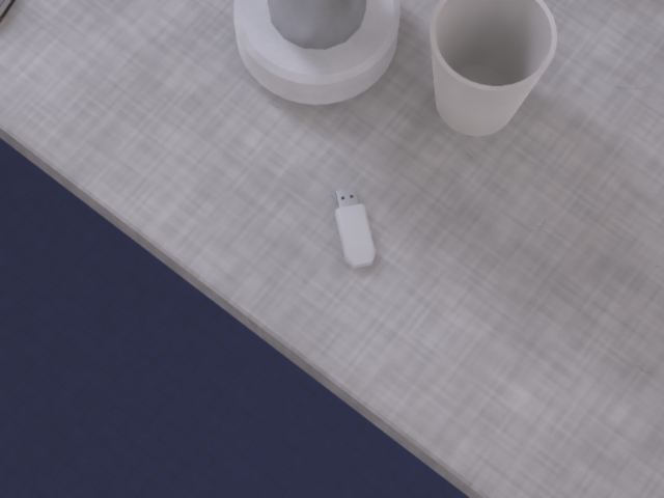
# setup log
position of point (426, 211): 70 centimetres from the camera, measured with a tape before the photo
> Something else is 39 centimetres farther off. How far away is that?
109 centimetres
